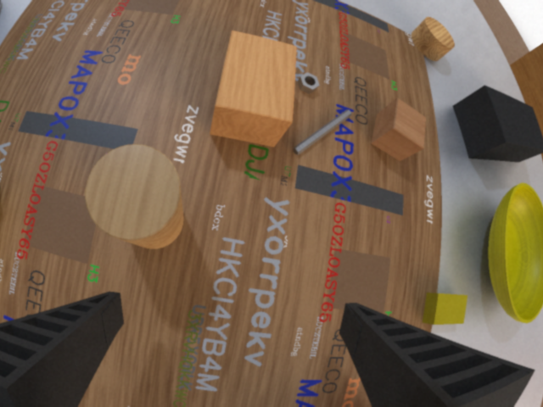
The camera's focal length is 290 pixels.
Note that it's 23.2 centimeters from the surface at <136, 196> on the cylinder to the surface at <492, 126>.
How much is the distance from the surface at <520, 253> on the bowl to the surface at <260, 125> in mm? about 259 mm
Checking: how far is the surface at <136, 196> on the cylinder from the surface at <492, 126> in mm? 232 mm
